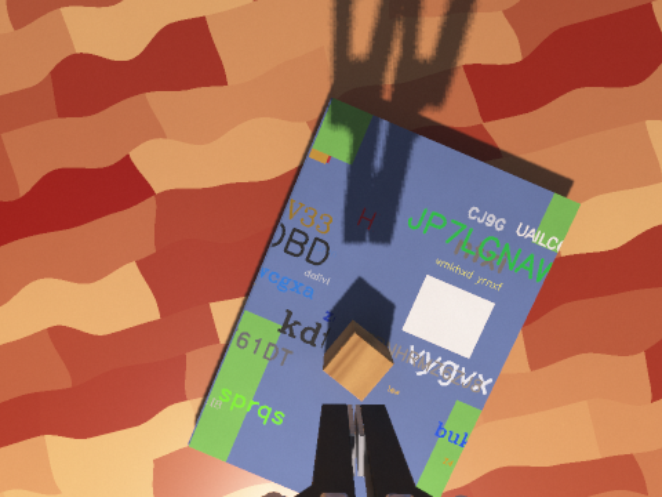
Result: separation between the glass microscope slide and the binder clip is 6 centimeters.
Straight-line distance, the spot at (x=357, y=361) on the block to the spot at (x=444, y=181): 10 centimeters.
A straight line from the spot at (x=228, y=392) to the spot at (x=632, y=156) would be 24 centimeters long.
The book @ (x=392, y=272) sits 23 centimeters from the camera.
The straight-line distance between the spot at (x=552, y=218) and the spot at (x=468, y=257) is 5 centimeters.
